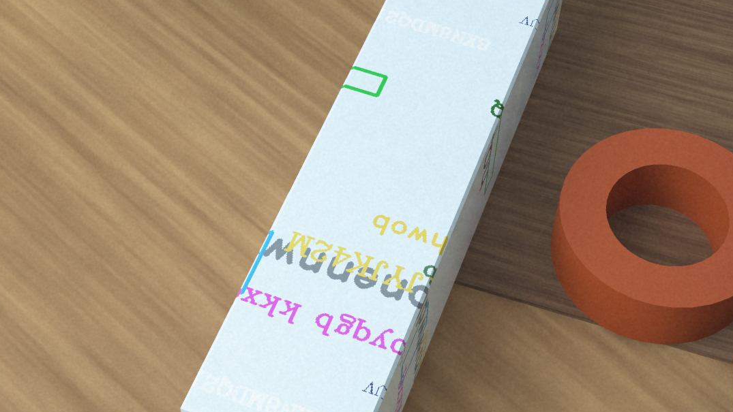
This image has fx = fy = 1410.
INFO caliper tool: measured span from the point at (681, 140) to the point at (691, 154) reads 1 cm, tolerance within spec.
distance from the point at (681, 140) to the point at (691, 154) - 1 cm
